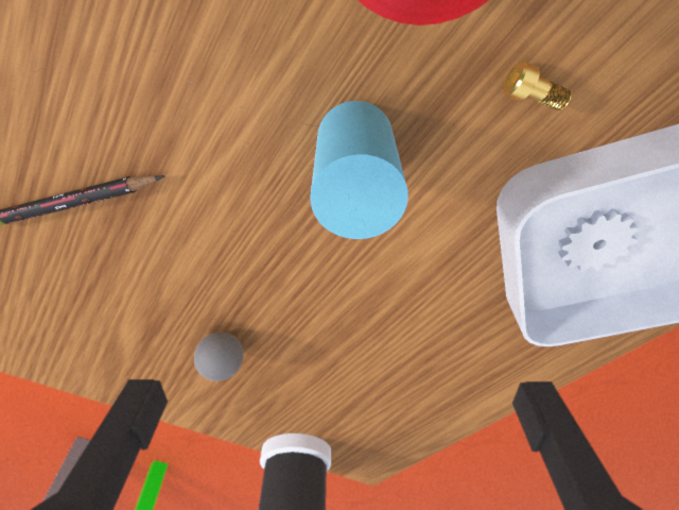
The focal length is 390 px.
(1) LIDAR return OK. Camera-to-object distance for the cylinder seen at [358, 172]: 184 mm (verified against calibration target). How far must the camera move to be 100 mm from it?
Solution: 84 mm
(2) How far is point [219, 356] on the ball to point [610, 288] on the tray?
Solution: about 334 mm
